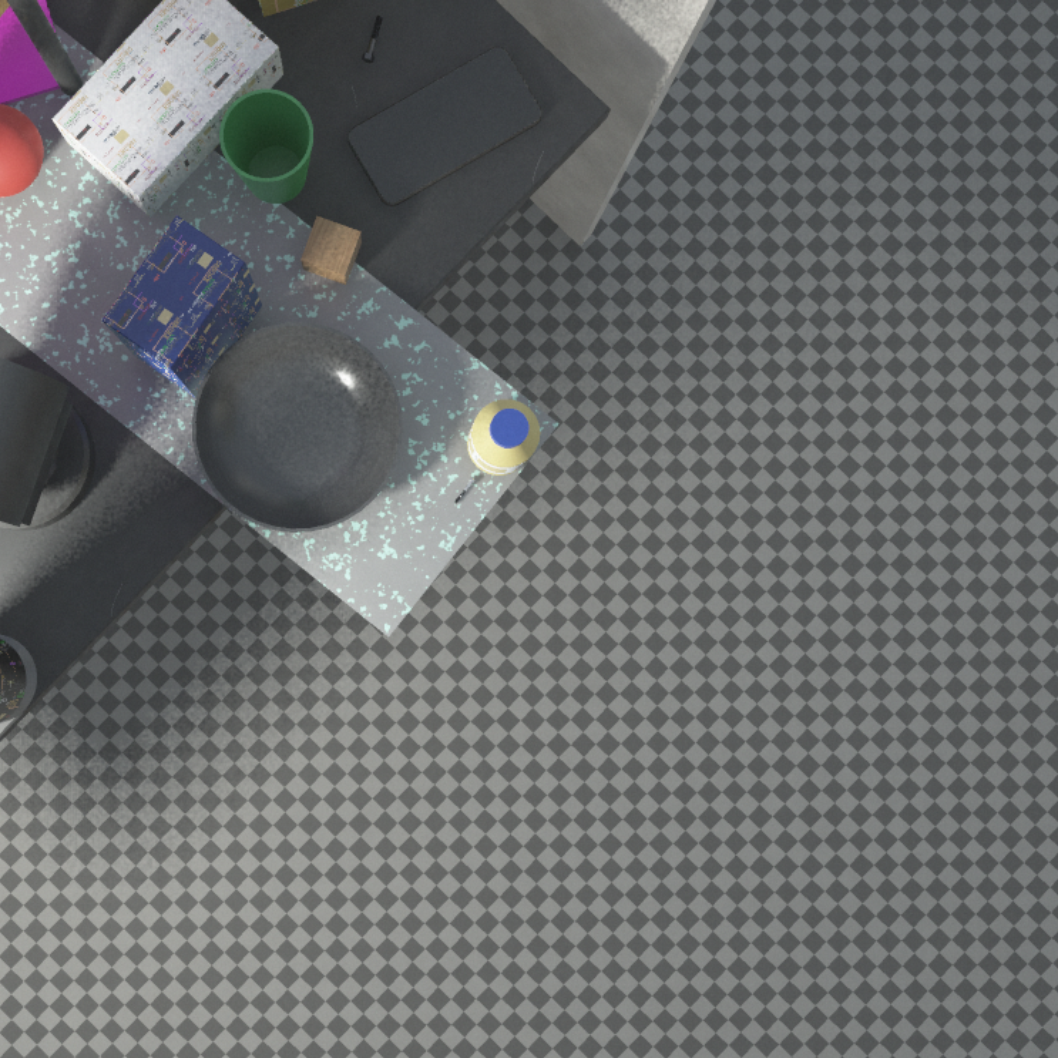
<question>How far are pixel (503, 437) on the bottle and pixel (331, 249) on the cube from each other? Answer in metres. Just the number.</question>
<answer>0.23</answer>
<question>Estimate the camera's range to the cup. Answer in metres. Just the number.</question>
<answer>1.35</answer>
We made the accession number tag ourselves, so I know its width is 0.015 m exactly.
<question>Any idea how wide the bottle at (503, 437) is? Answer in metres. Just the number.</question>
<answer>0.05</answer>
